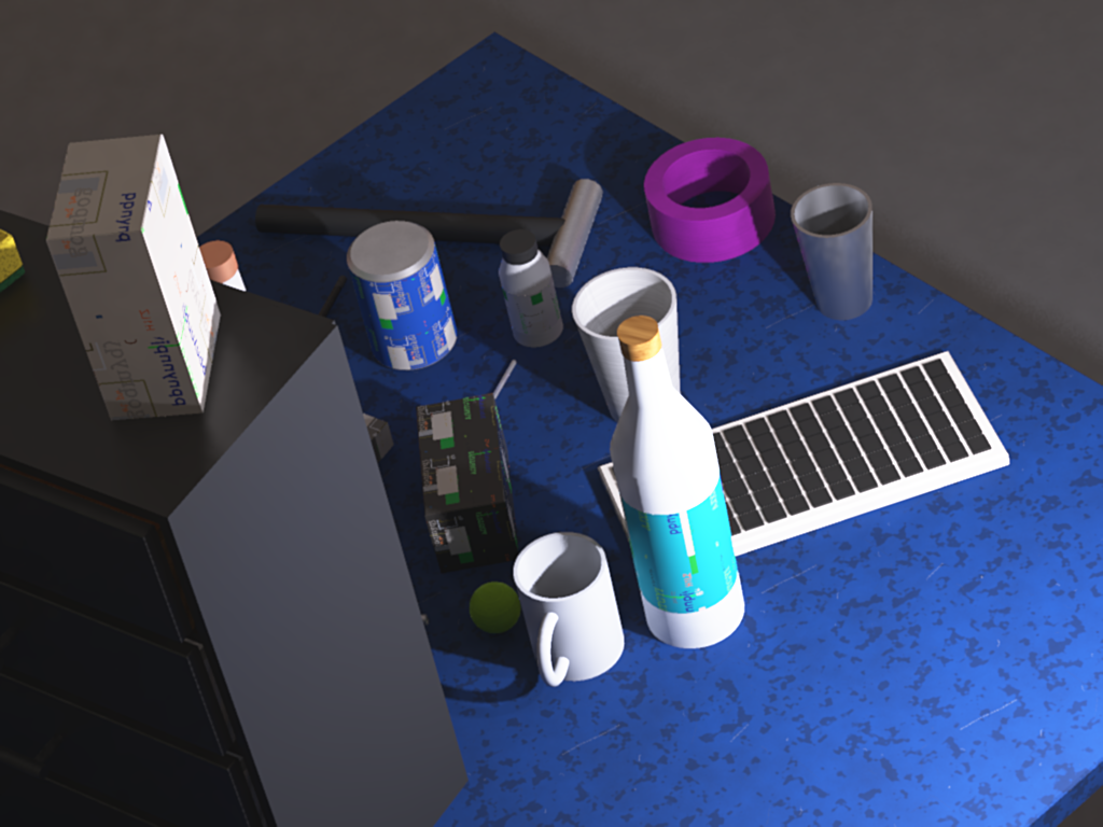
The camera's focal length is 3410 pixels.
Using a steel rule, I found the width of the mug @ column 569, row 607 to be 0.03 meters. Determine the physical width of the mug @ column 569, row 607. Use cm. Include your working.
Real span ≈ 3.0 cm (given)
There's nothing to calculate: the width is 3.0 cm.
